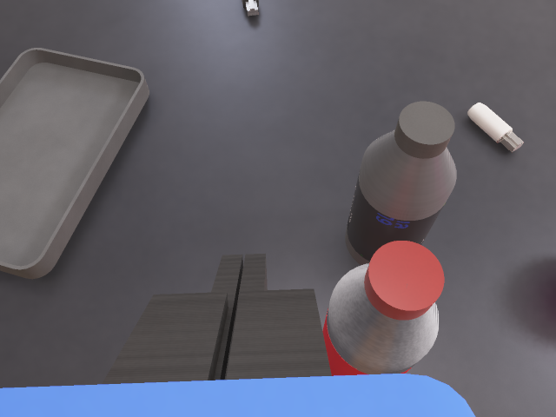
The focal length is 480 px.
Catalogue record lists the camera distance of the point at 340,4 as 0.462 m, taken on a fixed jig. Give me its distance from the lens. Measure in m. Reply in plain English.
That's 0.462 m.
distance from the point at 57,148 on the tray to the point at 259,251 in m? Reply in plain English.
Straight line: 0.184 m.
